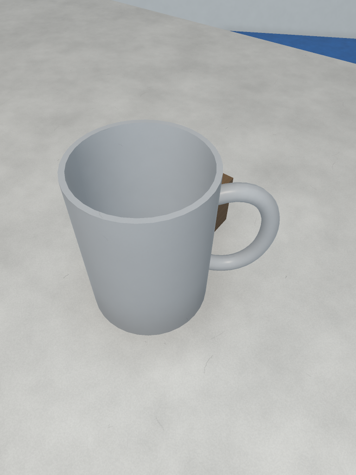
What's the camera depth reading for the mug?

15.4 cm

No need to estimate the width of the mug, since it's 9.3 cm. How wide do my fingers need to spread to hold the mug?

9.3 cm

